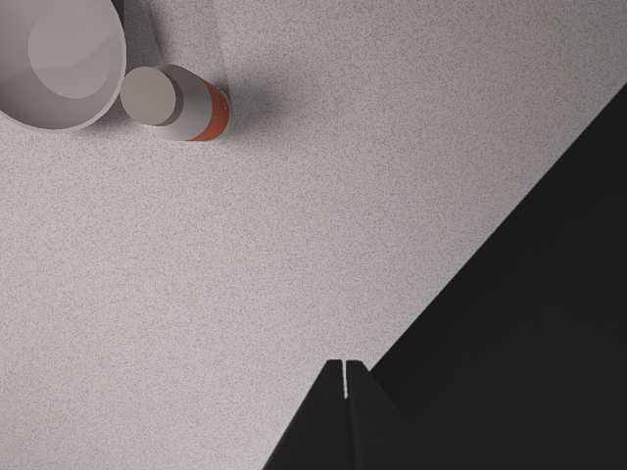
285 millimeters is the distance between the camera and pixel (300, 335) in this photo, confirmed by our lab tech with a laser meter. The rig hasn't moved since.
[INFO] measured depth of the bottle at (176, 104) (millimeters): 162
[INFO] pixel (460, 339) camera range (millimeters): 535
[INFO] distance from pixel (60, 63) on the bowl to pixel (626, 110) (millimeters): 694
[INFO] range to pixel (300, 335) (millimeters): 285
